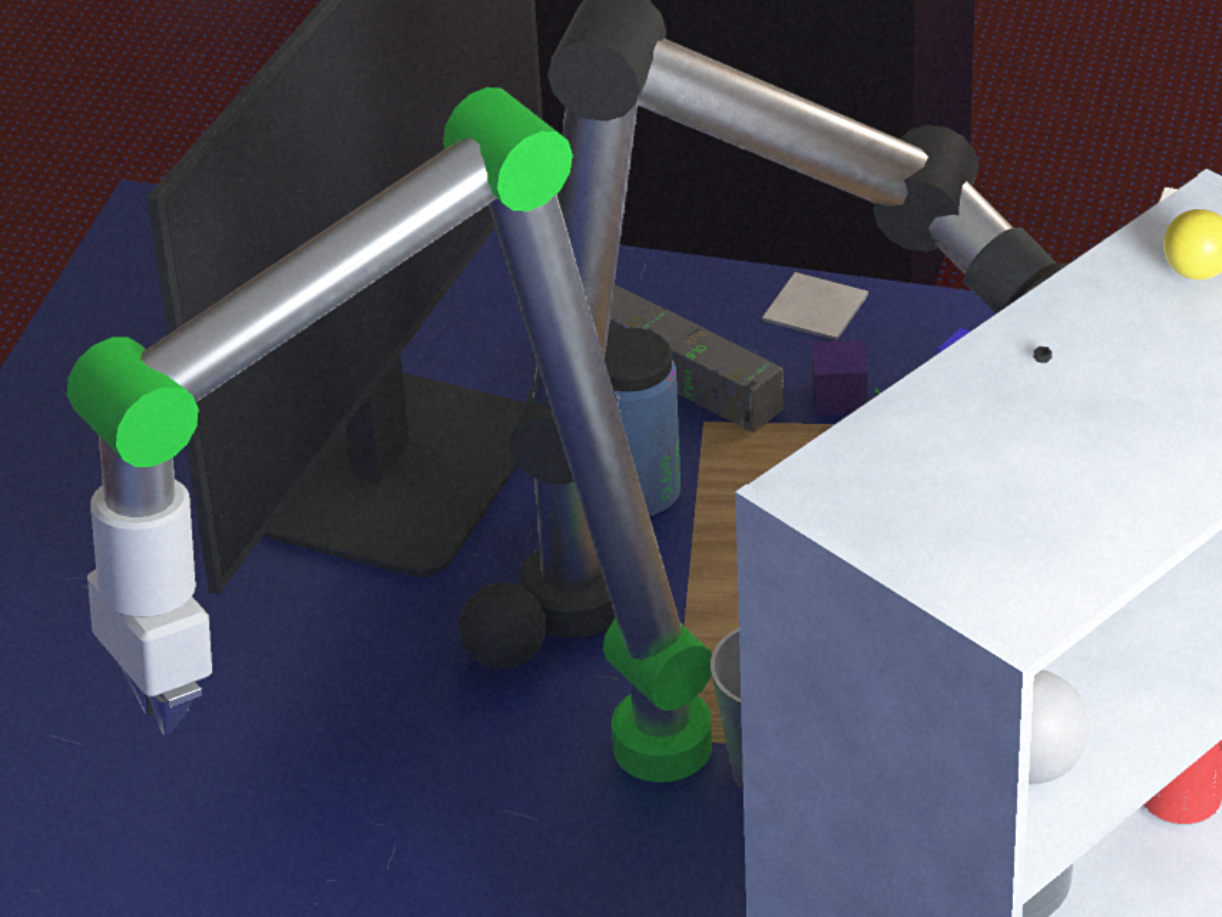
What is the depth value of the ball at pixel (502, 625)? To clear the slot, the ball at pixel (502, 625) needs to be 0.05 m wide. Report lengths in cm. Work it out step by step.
Real size ~ 6.4 cm
Edges: (459, 626), (545, 626)
Apparent size = 545 - 459 = 86 px
Focal length ~ 3470 px
Depth = focal length * real size / apparent size = 3470 * 6.4 / 86 = 258.2 cm
